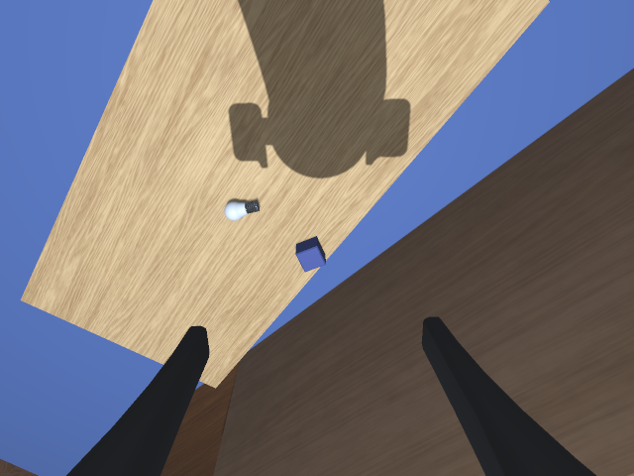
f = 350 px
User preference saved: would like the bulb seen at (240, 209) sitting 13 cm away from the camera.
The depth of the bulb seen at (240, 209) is 40.2 cm.
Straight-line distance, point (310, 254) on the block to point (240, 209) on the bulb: 9.9 cm.
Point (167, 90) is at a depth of 36.1 cm.
